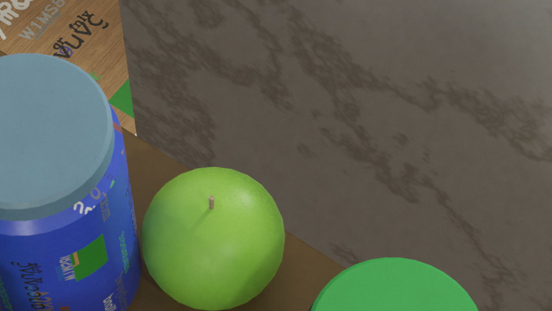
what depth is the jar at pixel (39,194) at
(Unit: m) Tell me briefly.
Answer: Roughly 0.567 metres from the viewpoint.
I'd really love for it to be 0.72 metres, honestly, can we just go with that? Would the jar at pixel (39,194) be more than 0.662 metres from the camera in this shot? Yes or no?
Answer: no
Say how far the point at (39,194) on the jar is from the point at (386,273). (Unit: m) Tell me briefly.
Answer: Roughly 0.159 metres.
